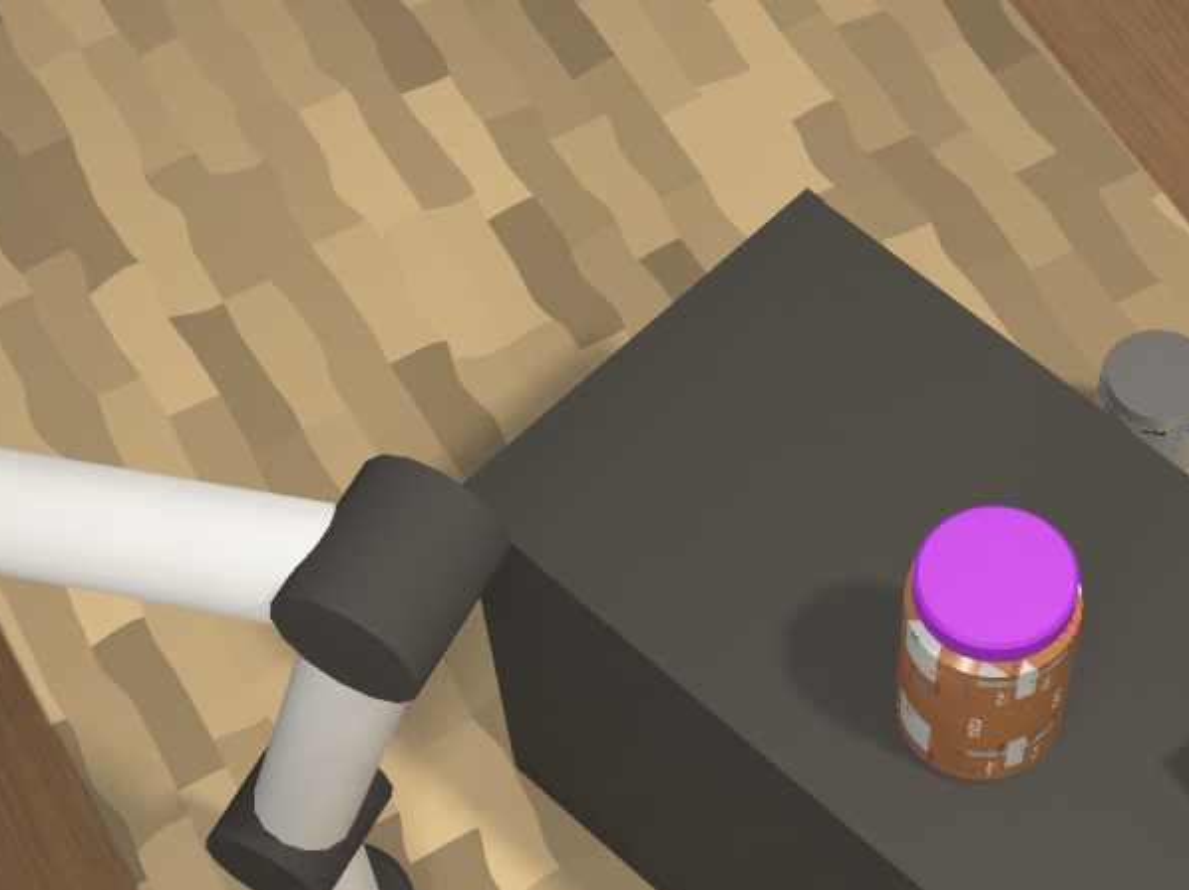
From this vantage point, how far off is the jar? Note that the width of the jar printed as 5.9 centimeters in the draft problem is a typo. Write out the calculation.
True size ≈ 7.1 cm
Opposite edges: (901, 632), (1073, 653)
Size in pixels = √((1073 - 901)² + (653 - 632)²) = 173 px
Focal length ≈ 2710 px
Depth = focal length · true size / size in pixels = 2710 · 7.1 / 173 = 111.2 cm
